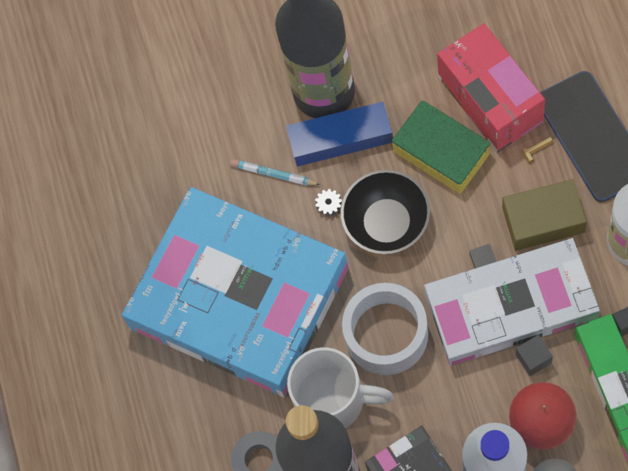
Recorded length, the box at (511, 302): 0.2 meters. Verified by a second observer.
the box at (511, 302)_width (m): 0.1
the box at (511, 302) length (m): 0.2
